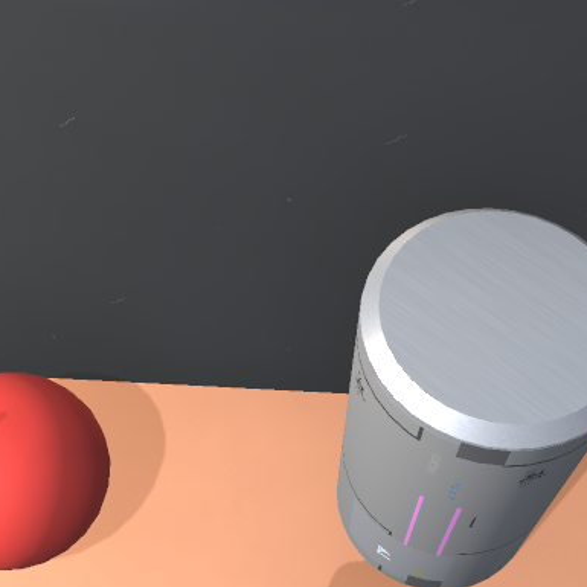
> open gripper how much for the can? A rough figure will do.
0.06 m
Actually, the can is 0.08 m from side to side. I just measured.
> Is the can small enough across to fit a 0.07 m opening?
no
